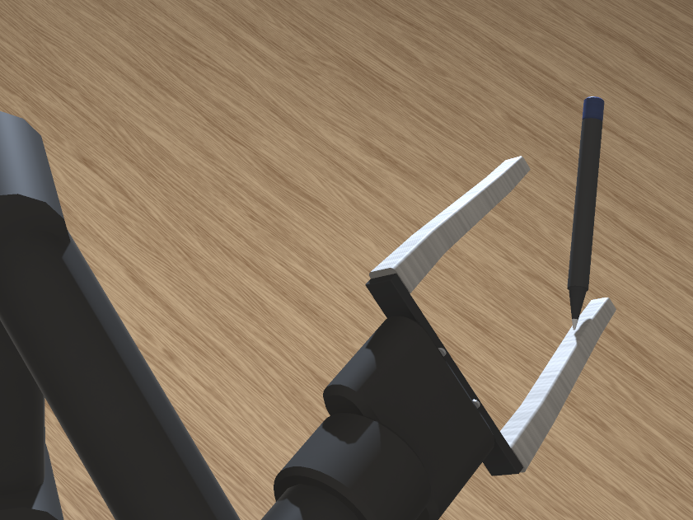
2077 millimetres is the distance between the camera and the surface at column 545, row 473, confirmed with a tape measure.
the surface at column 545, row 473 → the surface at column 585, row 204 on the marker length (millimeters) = 1311
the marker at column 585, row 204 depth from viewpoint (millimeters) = 802
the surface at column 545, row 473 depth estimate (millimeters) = 2077
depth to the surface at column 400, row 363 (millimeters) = 700
